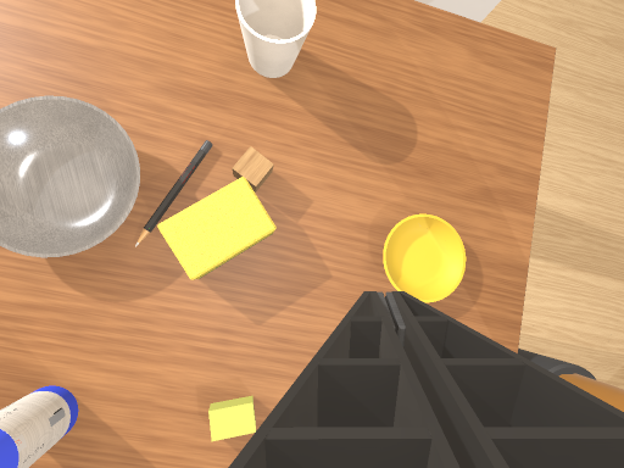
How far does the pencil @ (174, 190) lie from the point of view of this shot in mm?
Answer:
355
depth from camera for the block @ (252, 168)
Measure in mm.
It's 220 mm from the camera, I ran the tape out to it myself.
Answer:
220
